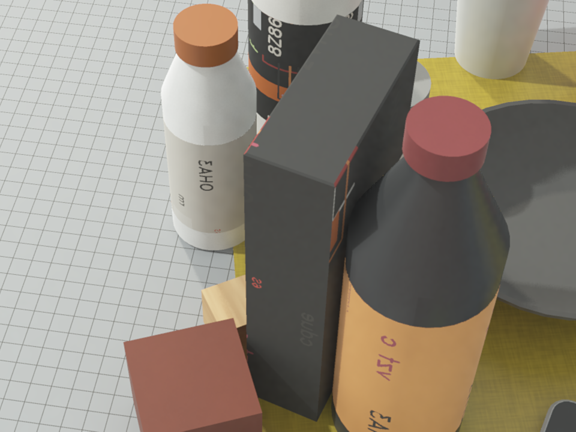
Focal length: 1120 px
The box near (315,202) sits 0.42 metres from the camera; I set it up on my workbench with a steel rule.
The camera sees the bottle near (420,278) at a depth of 0.418 metres.
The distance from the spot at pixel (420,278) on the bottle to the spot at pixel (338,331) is 0.085 metres.
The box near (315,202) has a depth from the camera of 0.42 metres.
